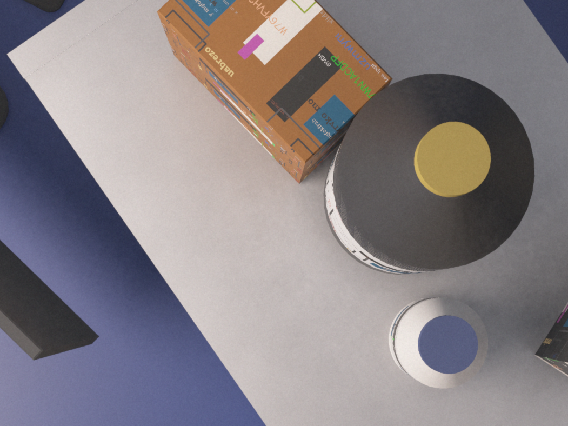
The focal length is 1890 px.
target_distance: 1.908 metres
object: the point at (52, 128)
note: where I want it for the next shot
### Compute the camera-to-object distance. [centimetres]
151.3

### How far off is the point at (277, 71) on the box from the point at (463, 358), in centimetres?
18

